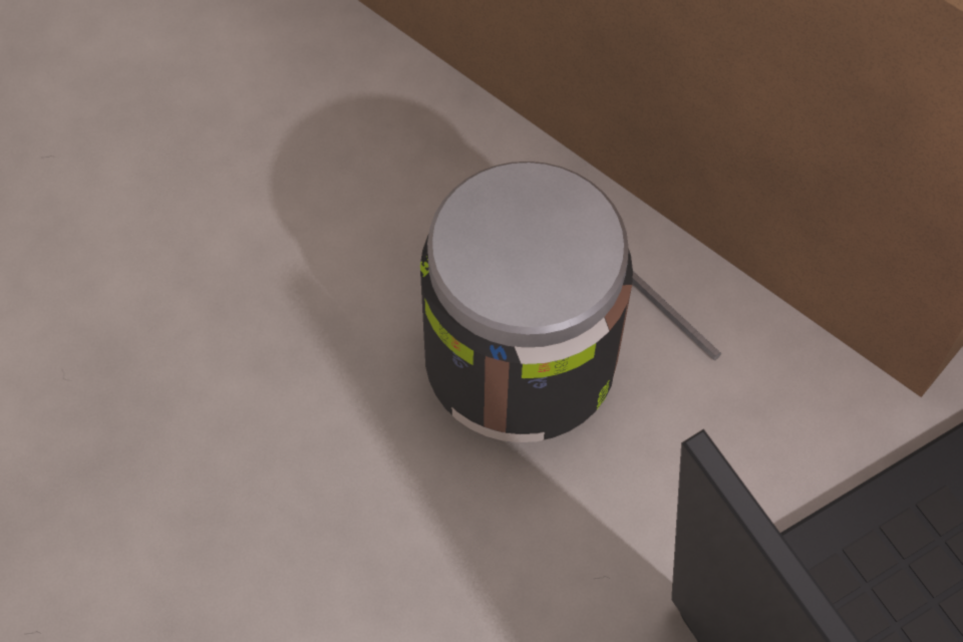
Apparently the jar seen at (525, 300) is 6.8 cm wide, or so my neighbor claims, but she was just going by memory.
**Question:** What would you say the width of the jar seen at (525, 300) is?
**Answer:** approx. 8 cm

